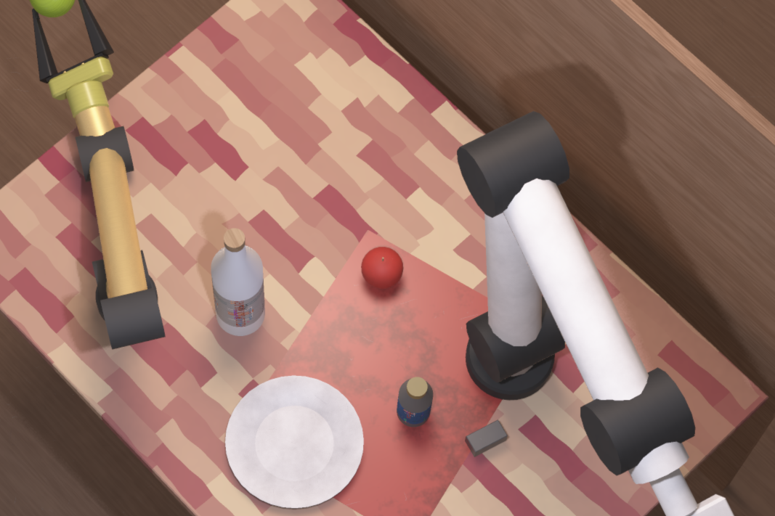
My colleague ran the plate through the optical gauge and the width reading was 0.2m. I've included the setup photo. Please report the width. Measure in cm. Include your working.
Physical span: about 20.0 cm (your figure)
There's nothing to calculate: the width is 20.0 cm.
